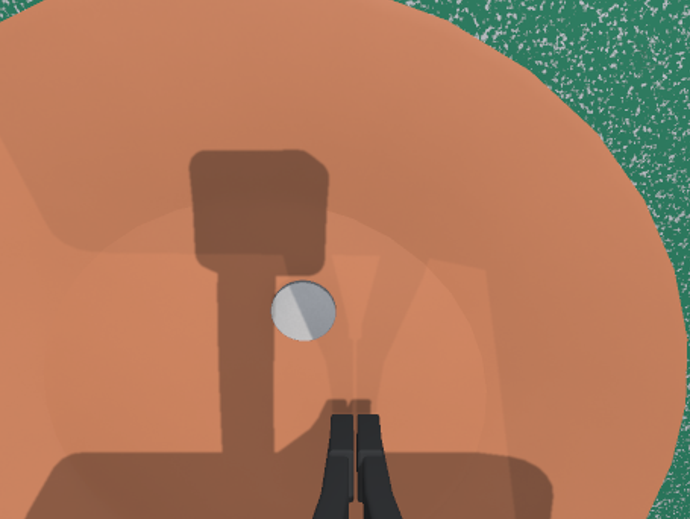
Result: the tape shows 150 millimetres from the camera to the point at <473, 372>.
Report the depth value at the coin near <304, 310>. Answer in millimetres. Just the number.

141

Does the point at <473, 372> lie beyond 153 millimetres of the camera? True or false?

False

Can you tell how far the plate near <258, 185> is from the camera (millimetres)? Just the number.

130

